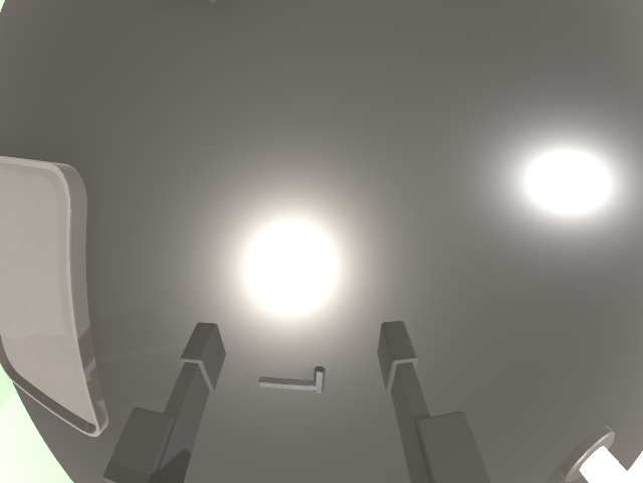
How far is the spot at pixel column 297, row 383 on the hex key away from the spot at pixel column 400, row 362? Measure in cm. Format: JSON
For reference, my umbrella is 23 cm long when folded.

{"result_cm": 7.9}

